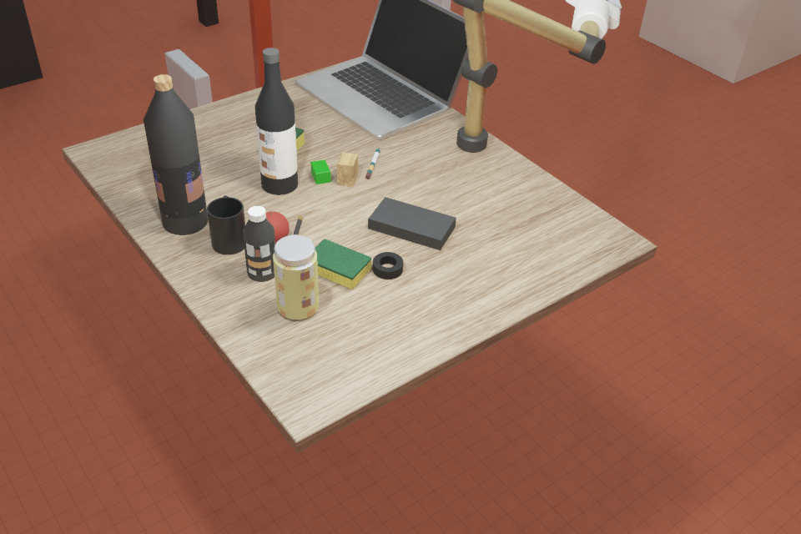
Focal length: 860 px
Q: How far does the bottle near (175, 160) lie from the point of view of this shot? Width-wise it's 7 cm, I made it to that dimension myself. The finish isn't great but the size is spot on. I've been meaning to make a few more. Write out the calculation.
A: Actual size ≈ 7.0 cm (your figure)
Opposite edges: (150, 159), (198, 150)
Size in the image = sqrt((198 - 150)^2 + (159 - 150)^2) = 49 px
Distance from the camera = focal length * actual size / size in the image = 860 * 7.0 / 49 = 122.9 cm
